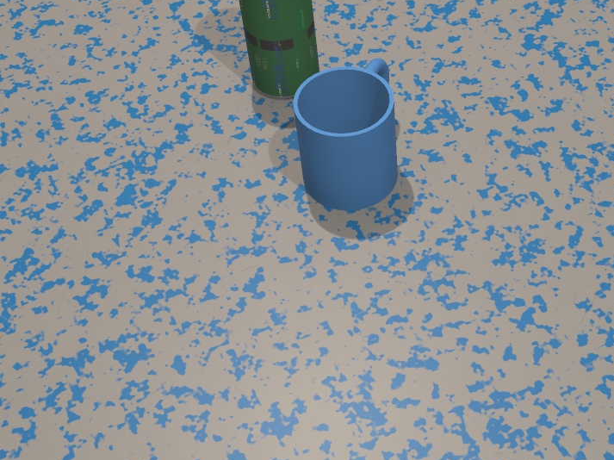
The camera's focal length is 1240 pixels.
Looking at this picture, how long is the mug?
~0.101 m
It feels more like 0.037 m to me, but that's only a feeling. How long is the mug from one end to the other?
~0.101 m
